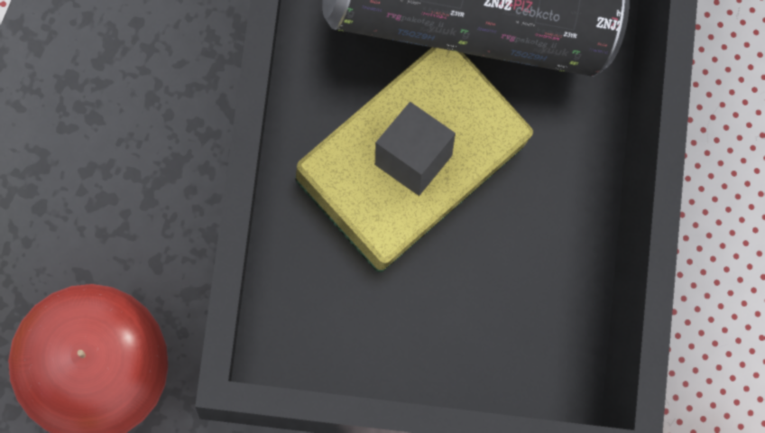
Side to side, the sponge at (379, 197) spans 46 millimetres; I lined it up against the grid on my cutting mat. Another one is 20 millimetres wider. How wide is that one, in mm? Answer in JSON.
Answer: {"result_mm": 66}
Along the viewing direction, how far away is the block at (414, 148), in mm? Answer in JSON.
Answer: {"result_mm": 547}
